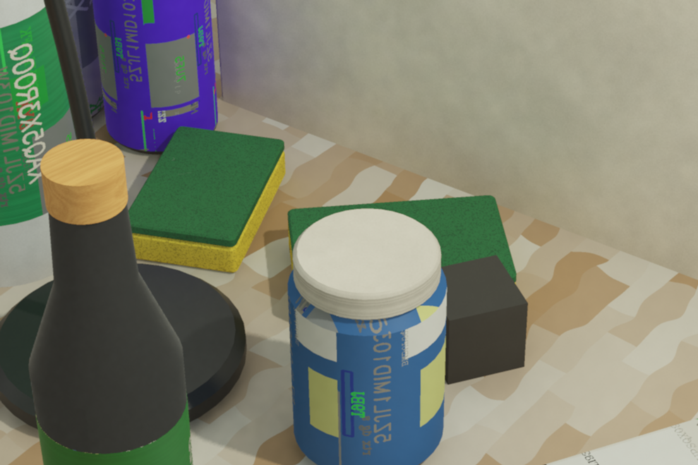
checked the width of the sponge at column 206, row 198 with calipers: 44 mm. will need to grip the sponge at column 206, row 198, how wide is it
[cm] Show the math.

Actual span ≈ 4.4 cm (as stated)
Answer: 4.4 cm
